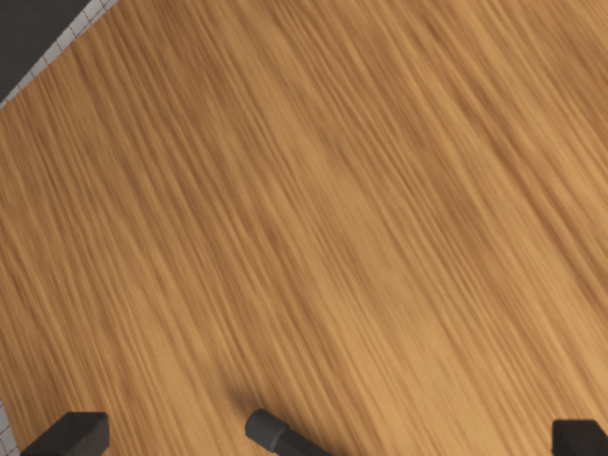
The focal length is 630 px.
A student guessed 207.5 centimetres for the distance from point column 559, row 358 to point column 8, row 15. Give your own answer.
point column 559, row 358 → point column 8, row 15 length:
171 centimetres
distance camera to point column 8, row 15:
157.6 centimetres
